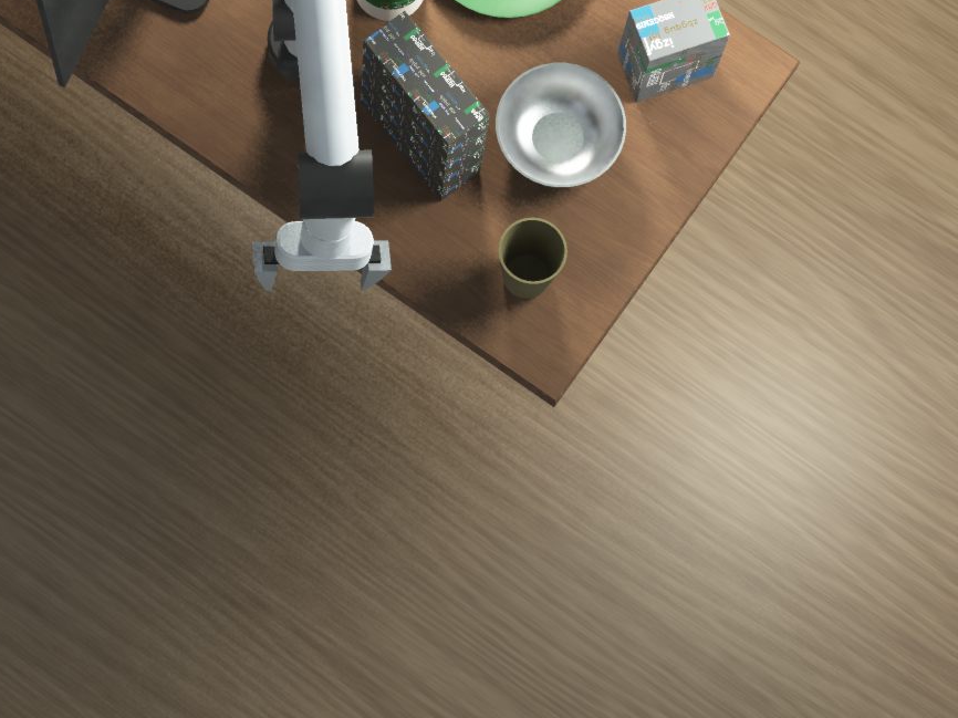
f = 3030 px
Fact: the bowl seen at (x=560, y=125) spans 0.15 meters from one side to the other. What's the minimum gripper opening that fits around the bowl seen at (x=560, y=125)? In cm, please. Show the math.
Actual size = 15.0 cm (from the question)
There's nothing to calculate: the width is 15.0 cm.
